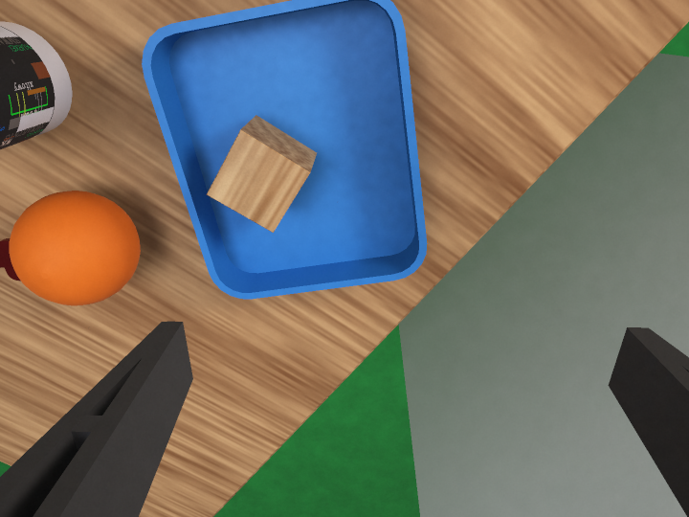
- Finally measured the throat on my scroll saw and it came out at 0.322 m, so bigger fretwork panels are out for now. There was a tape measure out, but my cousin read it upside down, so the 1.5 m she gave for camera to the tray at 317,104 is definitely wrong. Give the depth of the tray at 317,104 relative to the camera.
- 0.231 m or so.
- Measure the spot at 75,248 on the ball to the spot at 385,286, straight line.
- Around 0.157 m.
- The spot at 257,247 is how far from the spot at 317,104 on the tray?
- 0.083 m or so.
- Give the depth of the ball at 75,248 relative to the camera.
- 0.216 m, roughly.
